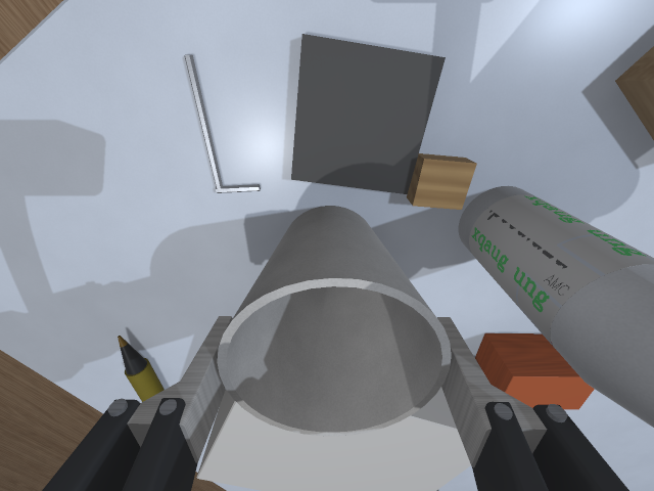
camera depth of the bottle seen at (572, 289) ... 10 cm
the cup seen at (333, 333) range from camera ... 16 cm
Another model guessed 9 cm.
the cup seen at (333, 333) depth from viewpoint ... 16 cm
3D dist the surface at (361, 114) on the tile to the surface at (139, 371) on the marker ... 23 cm
